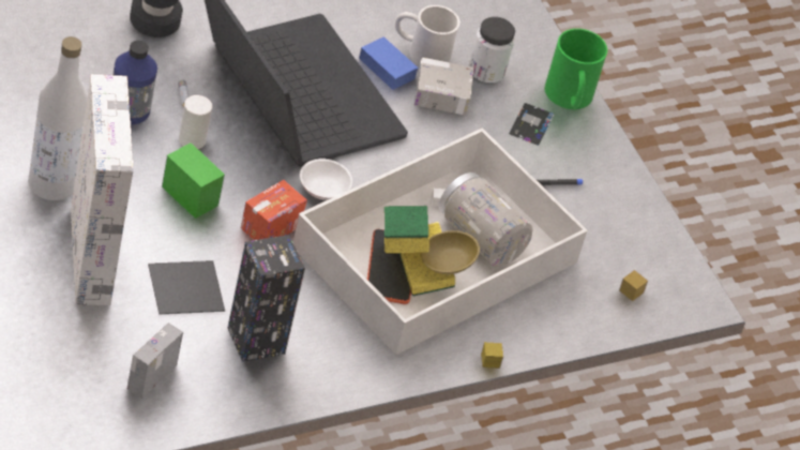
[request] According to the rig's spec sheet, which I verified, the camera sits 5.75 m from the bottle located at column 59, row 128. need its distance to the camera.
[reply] 5.75 m.
